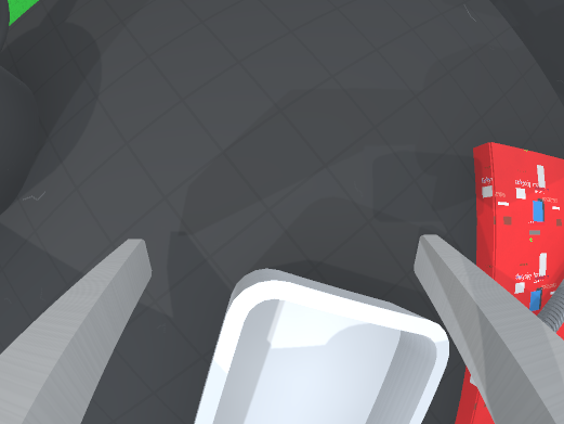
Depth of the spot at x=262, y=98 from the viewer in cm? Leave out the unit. 14
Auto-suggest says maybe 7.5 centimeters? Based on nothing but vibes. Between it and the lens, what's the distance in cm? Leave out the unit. 14
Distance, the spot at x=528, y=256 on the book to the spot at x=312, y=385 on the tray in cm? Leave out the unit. 13.2
